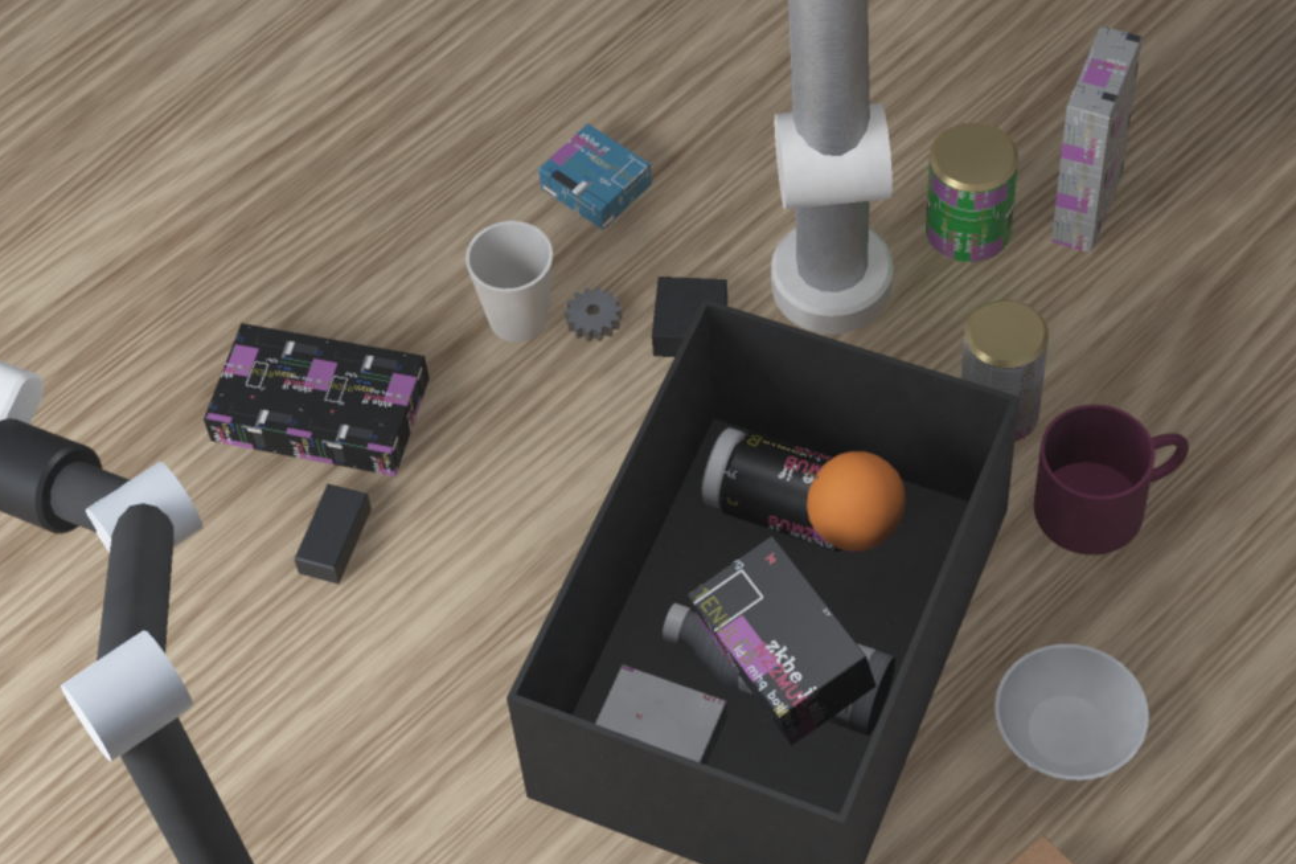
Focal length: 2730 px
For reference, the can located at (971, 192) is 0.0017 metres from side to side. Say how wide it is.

About 0.07 metres, going by the photo. Is 0.0017 metres a typo?

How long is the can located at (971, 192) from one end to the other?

0.12 metres.

